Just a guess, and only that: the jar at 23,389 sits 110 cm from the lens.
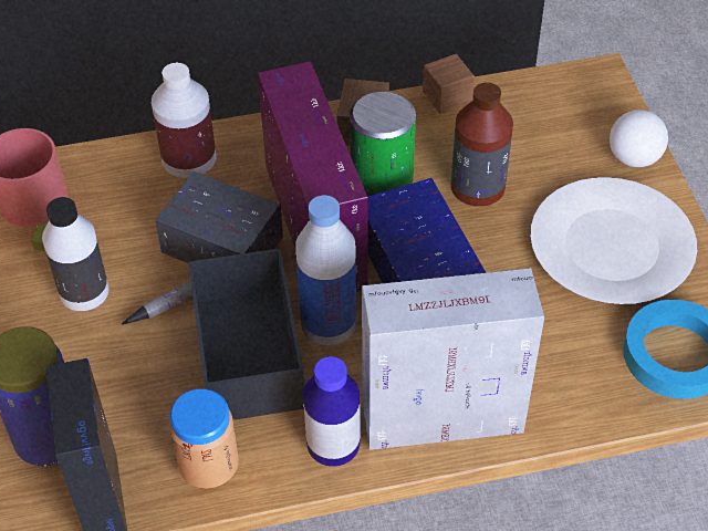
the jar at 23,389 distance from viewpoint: 119 cm
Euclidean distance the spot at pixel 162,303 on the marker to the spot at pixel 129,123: 63 cm
